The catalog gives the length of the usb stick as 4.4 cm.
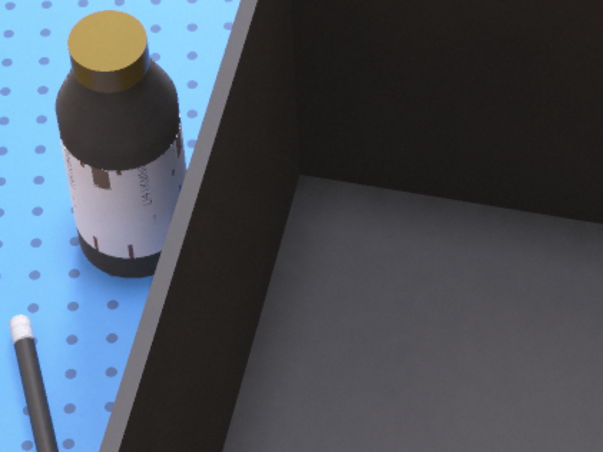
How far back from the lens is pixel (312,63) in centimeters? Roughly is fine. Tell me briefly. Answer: Somewhere near 100 cm.
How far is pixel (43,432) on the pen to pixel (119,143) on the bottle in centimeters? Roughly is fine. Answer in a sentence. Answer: It's about 12 cm.
